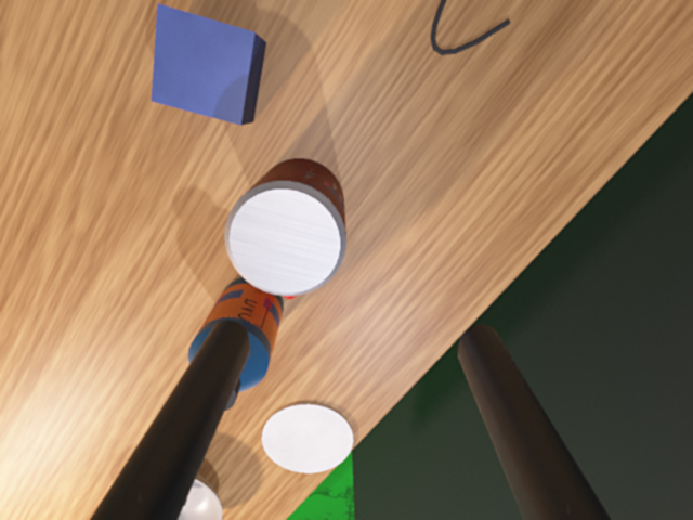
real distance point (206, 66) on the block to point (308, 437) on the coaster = 37cm
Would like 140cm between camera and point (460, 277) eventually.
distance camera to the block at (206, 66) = 25cm
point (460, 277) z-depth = 36cm
